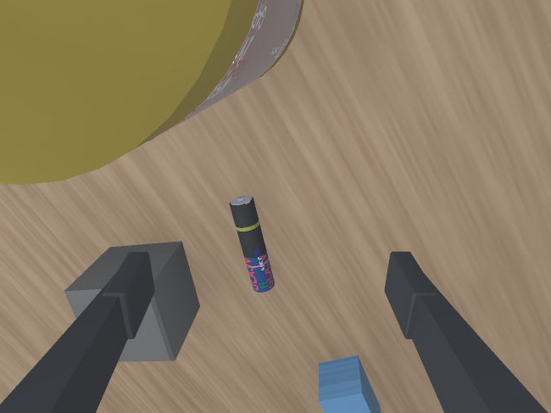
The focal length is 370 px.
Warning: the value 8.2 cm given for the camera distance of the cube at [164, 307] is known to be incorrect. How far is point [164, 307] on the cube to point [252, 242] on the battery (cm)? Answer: 4.4
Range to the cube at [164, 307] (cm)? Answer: 15
